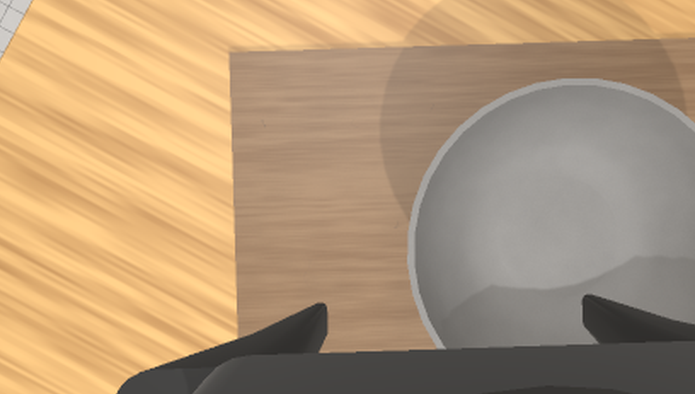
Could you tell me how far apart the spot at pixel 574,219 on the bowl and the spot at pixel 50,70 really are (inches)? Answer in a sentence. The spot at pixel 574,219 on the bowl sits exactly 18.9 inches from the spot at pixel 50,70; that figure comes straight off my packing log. I get 18.9 inches.
